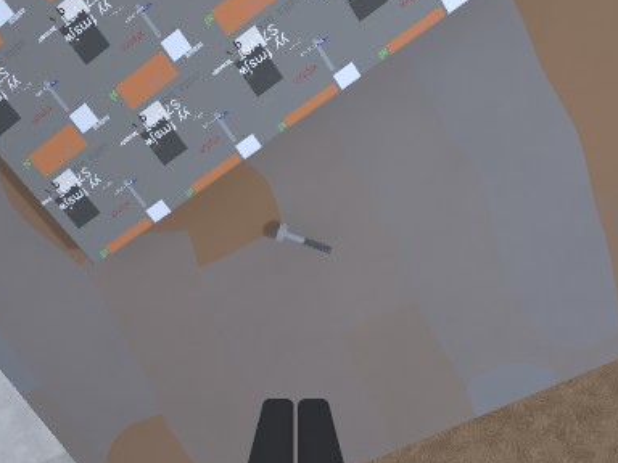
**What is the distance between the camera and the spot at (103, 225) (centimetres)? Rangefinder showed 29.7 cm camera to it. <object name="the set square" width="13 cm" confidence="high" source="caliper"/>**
29.7 cm

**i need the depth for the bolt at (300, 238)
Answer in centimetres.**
approx. 32.5 cm

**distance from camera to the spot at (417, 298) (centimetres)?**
approx. 34.6 cm

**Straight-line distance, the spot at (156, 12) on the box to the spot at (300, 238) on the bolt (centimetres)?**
approx. 14.3 cm

